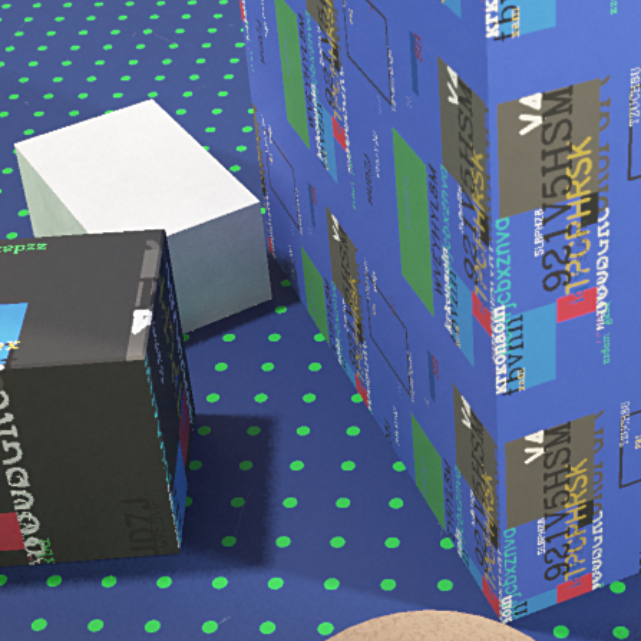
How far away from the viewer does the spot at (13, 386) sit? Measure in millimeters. 426 millimetres
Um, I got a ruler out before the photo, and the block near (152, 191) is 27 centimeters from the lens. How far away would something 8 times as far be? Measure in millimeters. 2160 millimetres
